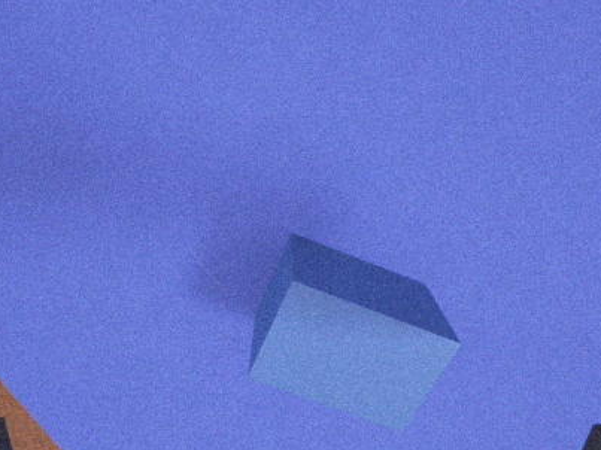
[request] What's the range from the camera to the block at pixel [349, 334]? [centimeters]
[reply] Close to 12.7 cm.
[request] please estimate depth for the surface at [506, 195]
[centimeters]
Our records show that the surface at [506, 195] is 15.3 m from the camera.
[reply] Roughly 15.3 cm. The 15.3 m figure must have the wrong number or unit.
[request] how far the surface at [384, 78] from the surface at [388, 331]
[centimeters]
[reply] About 7 cm.
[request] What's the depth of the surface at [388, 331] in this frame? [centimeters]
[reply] Somewhere near 12.7 cm.
